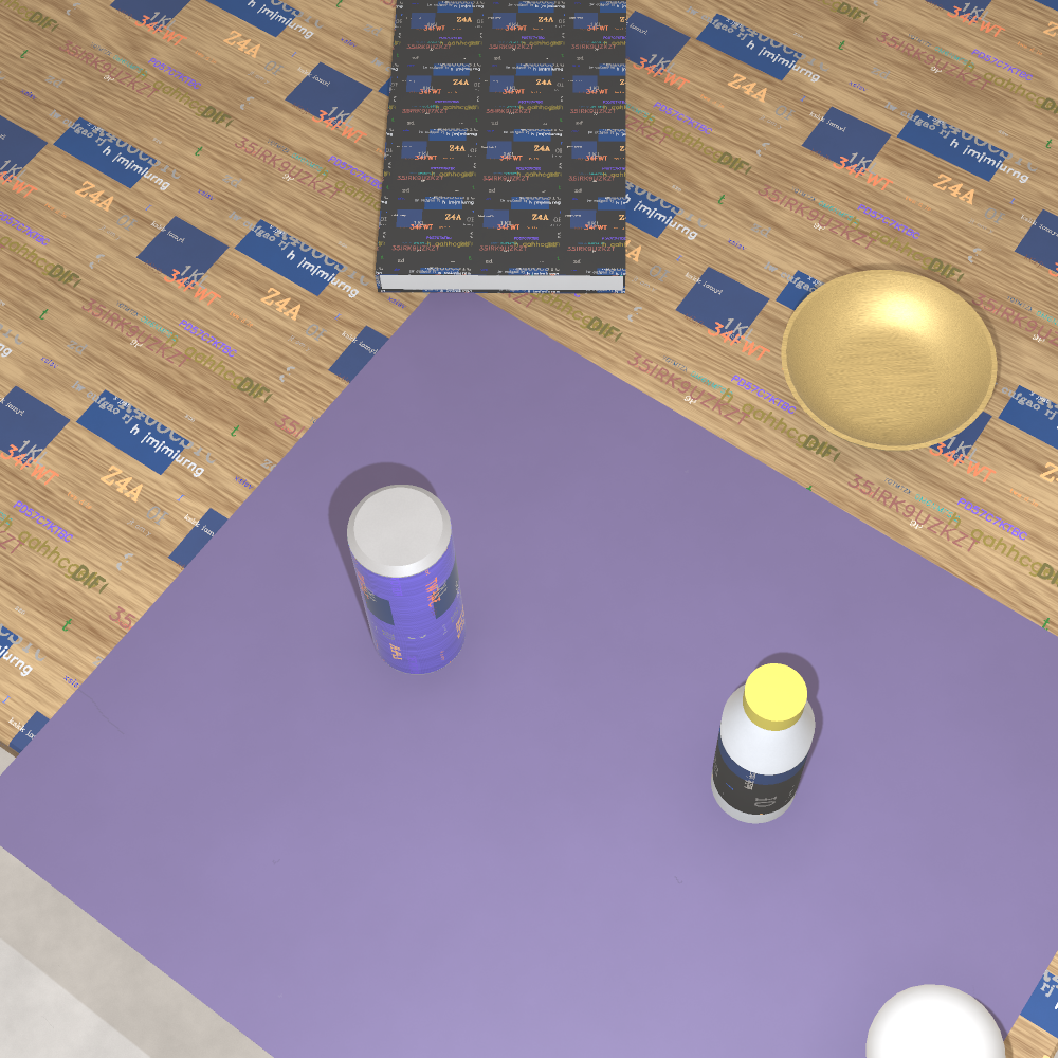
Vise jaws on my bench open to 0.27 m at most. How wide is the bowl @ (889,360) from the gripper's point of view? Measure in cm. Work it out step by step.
Distance: about 107.2 cm
Edges: (782, 360), (996, 360)
Size in pixels = 996 - 782 = 214 px
Focal length: about 1800 px
Actual size = distance * size in pixels / focal length = 107.2 * 214 / 1800 = 12.7 cm
